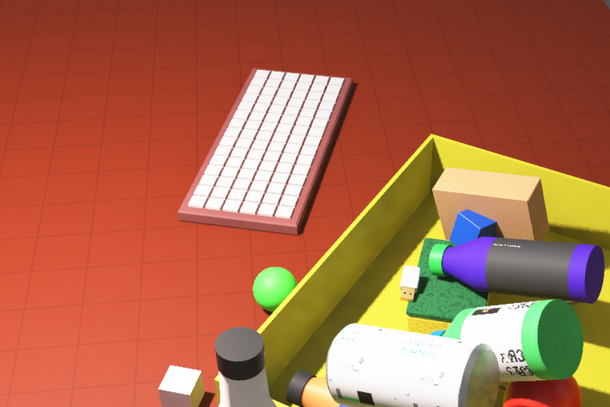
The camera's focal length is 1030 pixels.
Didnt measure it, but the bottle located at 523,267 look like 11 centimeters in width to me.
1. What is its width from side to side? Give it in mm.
About 50 millimeters.
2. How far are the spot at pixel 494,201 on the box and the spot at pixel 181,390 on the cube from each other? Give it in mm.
About 337 millimeters.
